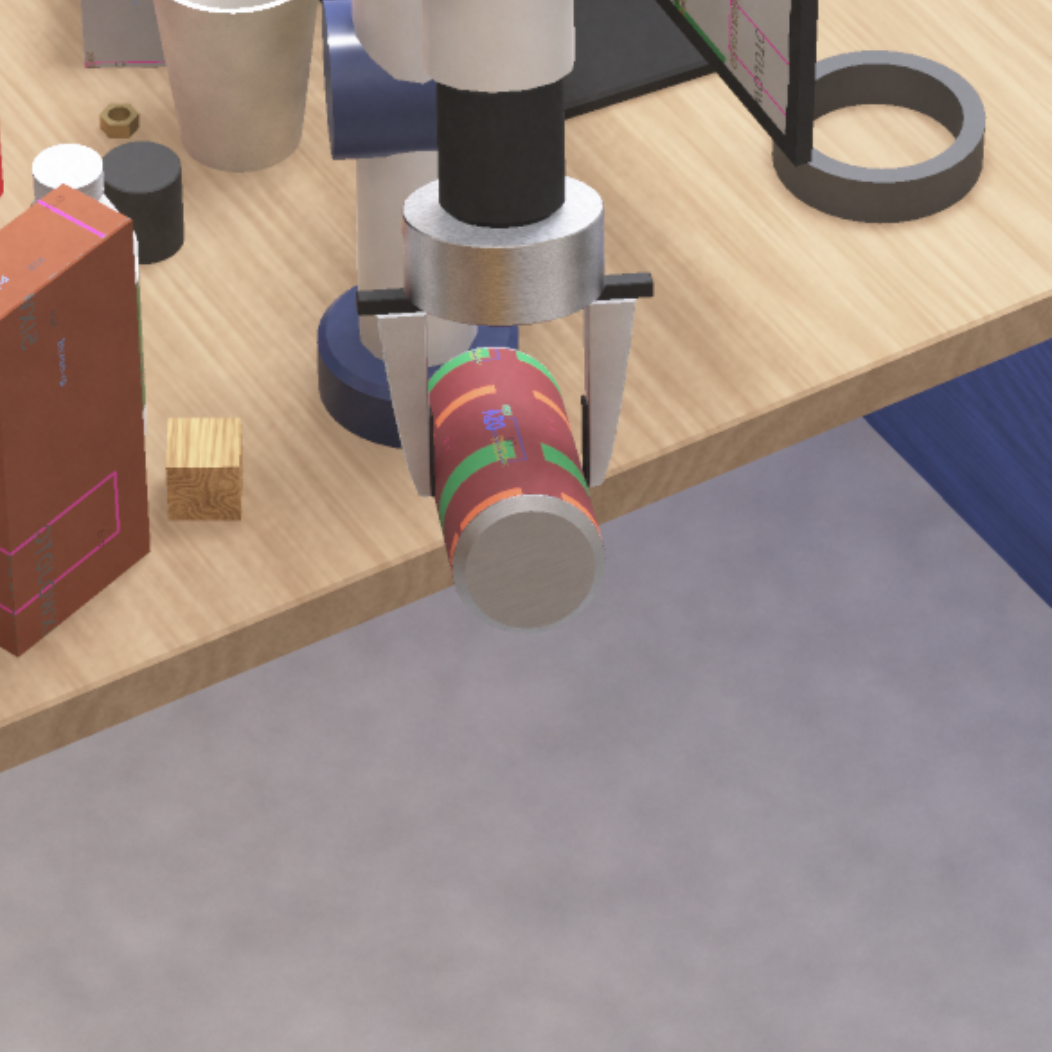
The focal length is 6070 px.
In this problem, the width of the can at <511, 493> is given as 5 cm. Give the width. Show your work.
True span = 5.0 cm, as given
So the width is 5.0 cm.
